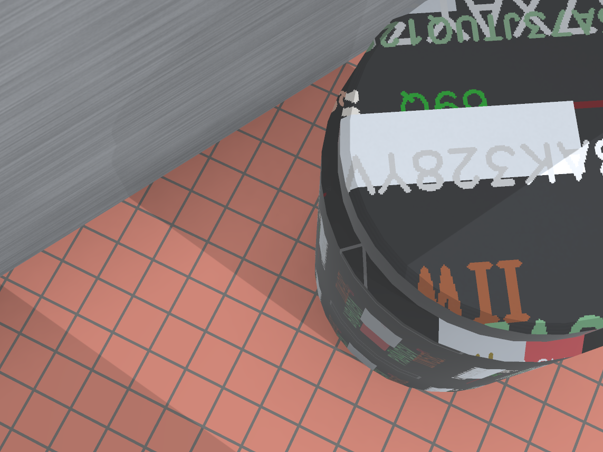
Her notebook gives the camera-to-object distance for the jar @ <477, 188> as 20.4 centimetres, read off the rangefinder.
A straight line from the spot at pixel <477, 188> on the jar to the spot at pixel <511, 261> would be 2.1 centimetres long.
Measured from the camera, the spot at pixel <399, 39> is 21.6 centimetres away.
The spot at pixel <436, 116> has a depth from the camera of 21 centimetres.
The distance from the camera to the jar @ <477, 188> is 20.4 centimetres.
